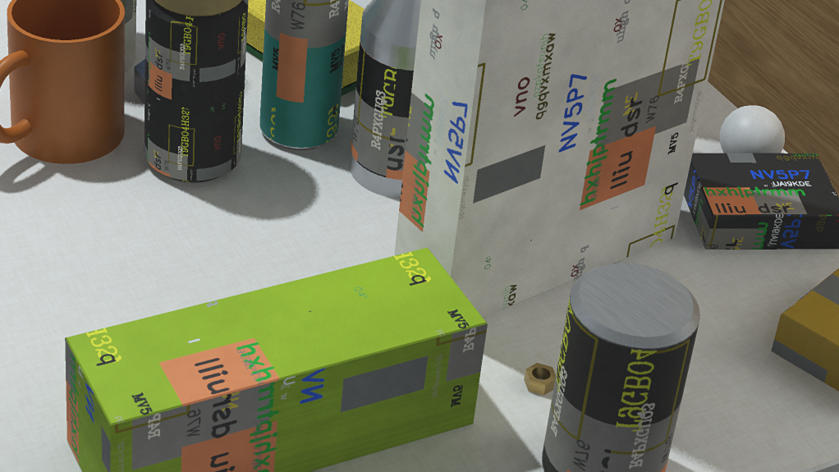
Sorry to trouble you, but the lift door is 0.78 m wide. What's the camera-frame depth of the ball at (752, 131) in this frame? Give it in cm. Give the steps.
Actual size ≈ 4.1 cm
Opposite edges: (721, 129), (783, 129)
Size in the image = 783 - 721 = 62 px
Focal length ≈ 1880 px
Distance from the camera = focal length · actual size / size in the image = 1880 · 4.1 / 62 = 124.3 cm
